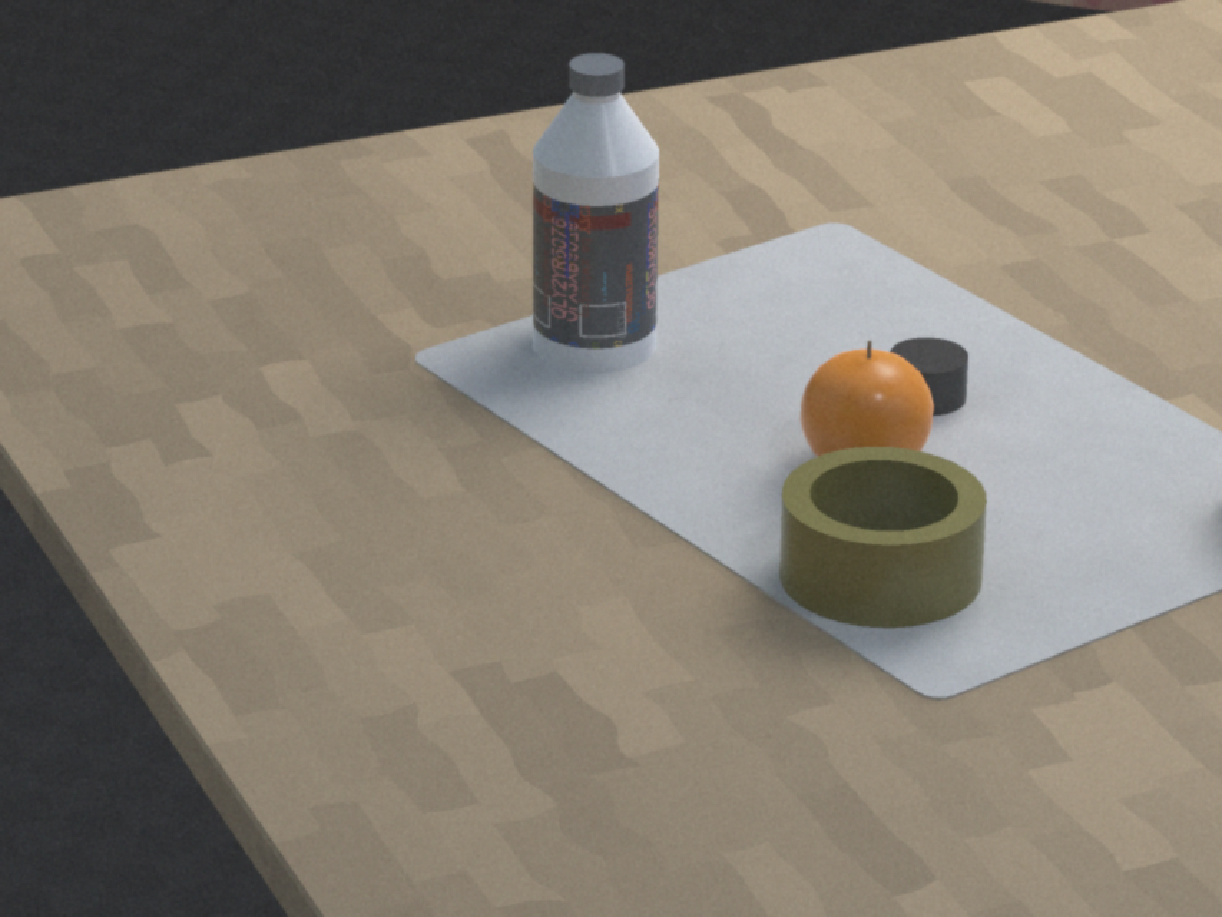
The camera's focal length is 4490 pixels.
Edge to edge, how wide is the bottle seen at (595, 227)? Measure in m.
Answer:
0.07 metres
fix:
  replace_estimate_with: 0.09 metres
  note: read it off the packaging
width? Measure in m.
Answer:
0.09 metres
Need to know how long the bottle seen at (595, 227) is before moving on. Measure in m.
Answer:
0.24 metres
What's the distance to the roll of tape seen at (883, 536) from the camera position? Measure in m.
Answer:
2.98 metres
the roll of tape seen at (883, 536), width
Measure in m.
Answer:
0.14 metres
